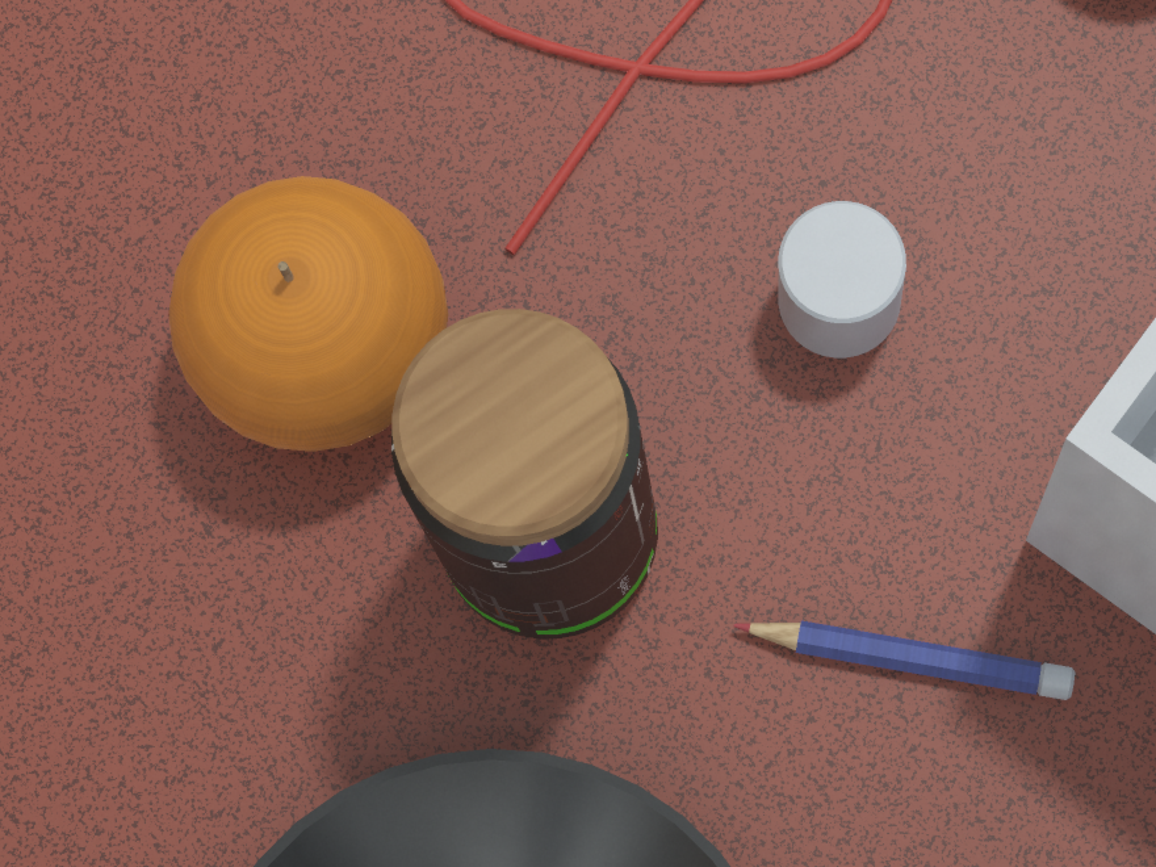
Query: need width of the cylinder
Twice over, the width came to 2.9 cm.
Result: 2.9 cm.
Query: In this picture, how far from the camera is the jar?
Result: 59.7 cm.
